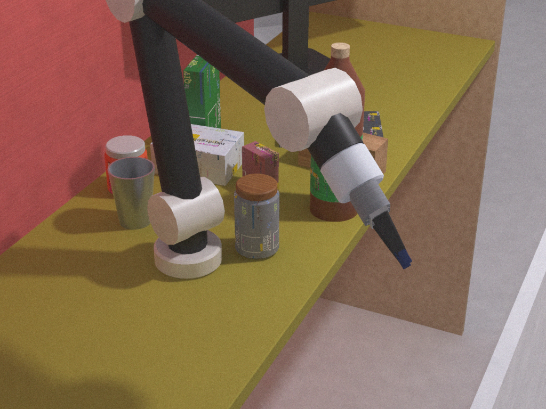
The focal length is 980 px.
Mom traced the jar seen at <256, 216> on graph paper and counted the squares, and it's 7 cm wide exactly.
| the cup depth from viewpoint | 161 cm |
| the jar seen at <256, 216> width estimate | 7 cm |
